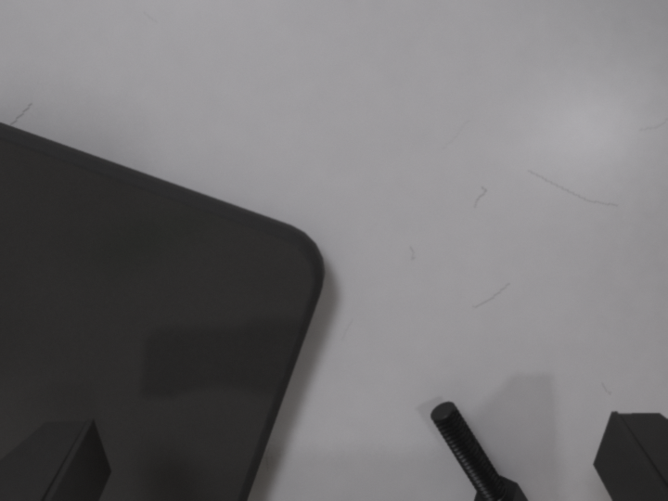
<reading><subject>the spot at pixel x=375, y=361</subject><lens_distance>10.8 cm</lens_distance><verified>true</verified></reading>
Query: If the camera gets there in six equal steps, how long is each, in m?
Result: 0.018 meters
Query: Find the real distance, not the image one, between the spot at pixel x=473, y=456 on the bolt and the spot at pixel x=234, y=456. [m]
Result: about 0.049 meters
